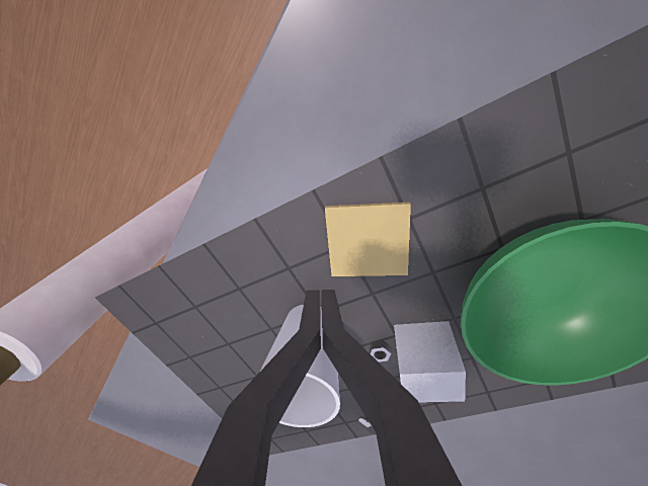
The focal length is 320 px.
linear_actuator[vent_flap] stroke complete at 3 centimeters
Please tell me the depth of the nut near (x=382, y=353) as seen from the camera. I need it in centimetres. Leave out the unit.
33
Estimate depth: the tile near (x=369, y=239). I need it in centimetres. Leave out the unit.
26
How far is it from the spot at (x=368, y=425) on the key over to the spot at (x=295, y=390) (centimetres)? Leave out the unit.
34
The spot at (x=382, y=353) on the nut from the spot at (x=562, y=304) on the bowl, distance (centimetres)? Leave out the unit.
17
